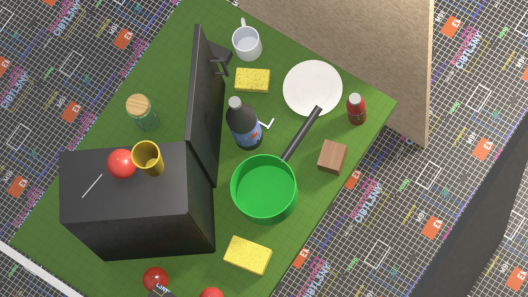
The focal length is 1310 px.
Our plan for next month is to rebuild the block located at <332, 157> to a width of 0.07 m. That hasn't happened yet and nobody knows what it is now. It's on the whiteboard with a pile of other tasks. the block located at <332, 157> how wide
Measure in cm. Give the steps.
Distance ~ 338.8 cm
Endpoints: (320, 153), (344, 161)
Size in the image = sqrt((344 - 320)**2 + (161 - 153)**2) = 25 px
Real size = distance * size in the image / focal length = 338.8 * 25 / 1310 = 6.5 cm
